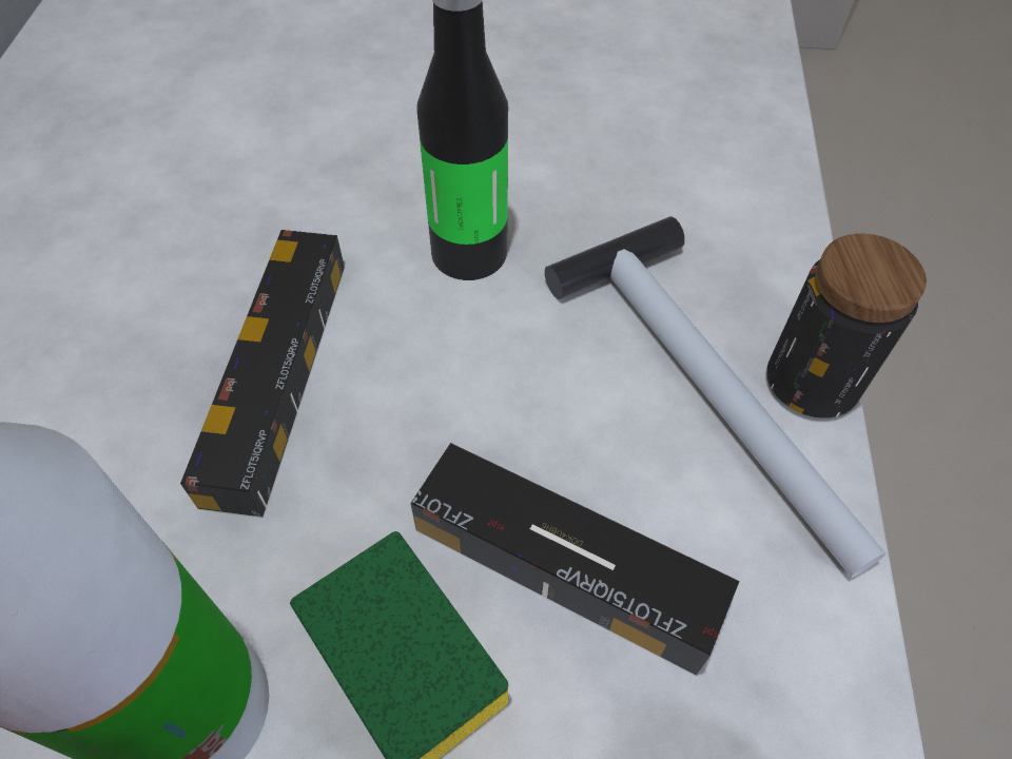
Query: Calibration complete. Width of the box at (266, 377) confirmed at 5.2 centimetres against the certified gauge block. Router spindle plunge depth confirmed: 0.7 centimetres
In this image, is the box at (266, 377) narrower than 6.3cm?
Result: Yep
